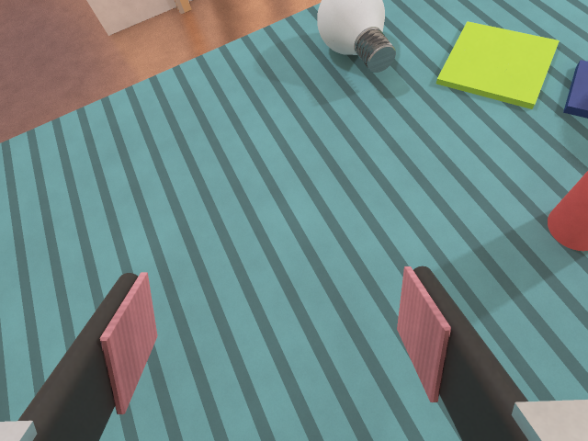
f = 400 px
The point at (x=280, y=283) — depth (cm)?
around 27.6 cm
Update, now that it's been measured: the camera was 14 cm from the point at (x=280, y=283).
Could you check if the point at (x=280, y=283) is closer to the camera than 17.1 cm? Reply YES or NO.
YES
